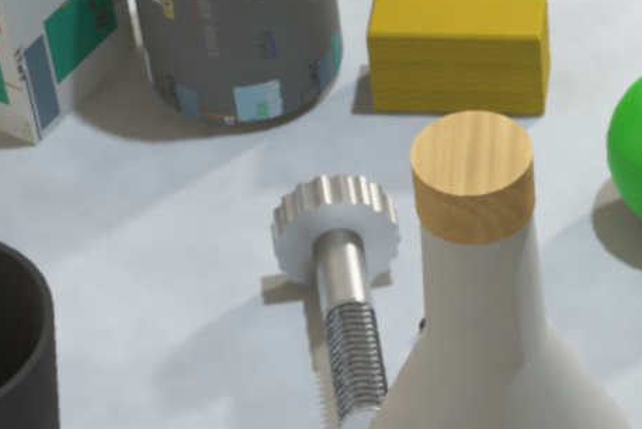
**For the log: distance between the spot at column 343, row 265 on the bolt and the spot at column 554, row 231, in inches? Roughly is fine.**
Around 4 in.

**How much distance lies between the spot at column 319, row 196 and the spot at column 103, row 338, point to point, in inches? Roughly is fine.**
Around 4 in.

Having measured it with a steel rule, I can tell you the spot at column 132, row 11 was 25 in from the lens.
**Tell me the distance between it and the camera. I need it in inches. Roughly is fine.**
25 in.

